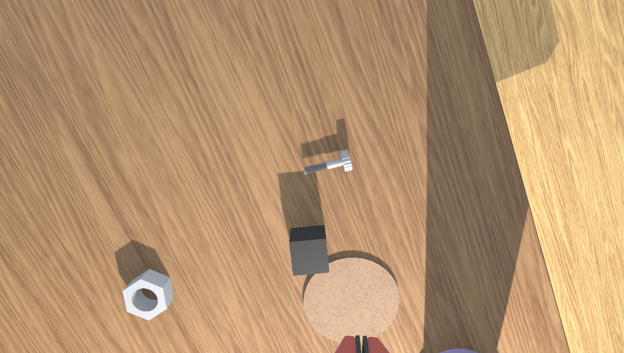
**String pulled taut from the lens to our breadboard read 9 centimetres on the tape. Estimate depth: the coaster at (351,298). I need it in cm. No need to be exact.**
37

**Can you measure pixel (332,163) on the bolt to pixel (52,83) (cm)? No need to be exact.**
26

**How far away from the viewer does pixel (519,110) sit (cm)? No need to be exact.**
94

